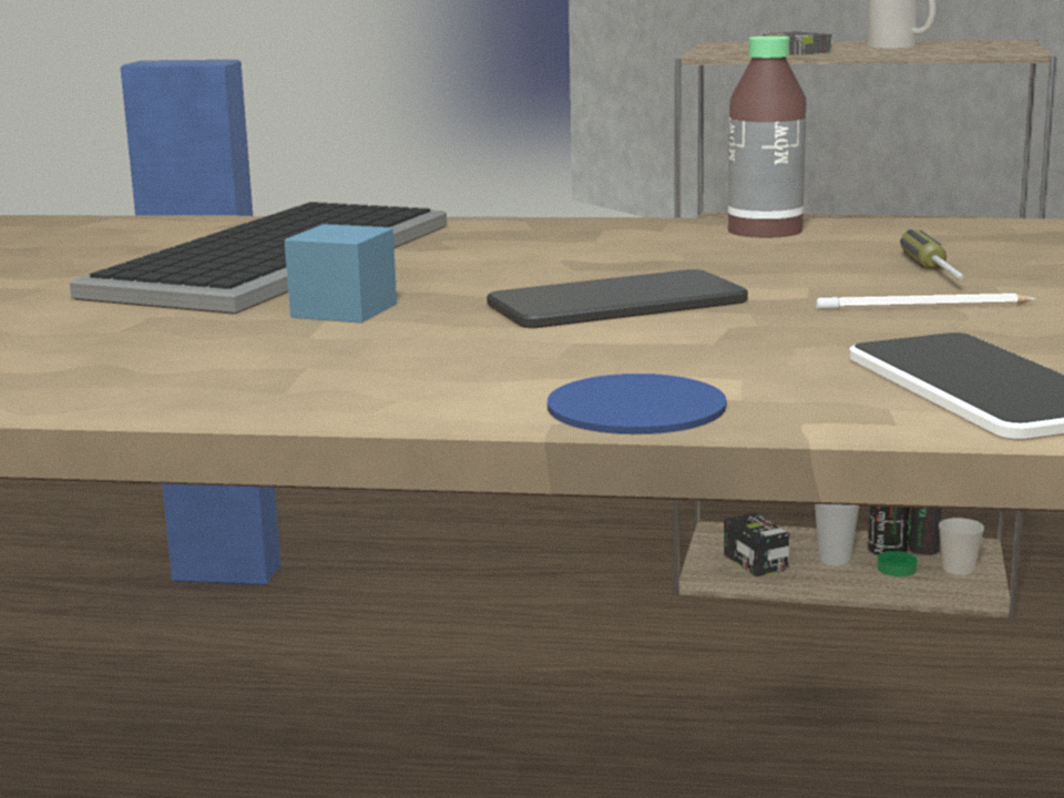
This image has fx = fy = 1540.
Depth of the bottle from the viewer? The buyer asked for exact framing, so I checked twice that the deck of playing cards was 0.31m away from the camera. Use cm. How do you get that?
Actual size ≈ 14.8 cm
Edges: (765, 237), (769, 37)
Apparent size = √((769 - 765)² + (237 - 37)²) = 200 px
Depth = focal length · actual size / apparent size = 1540 · 14.8 / 200 = 114.0 cm
